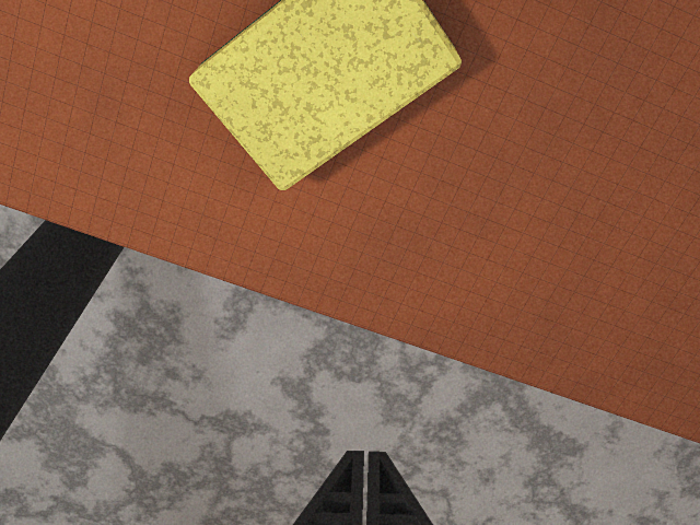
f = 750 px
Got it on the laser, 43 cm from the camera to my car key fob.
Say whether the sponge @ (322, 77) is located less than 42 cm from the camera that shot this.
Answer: yes
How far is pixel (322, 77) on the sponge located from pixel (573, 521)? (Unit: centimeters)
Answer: 140
